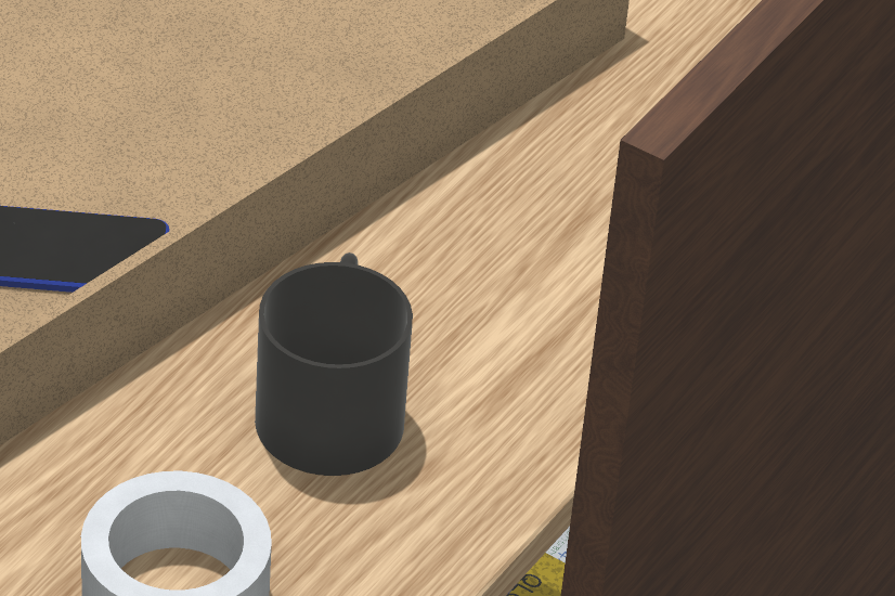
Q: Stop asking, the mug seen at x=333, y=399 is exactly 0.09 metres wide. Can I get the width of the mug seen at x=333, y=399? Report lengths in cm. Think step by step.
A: True size = 9.0 cm (as stated)
So the width is 9.0 cm.
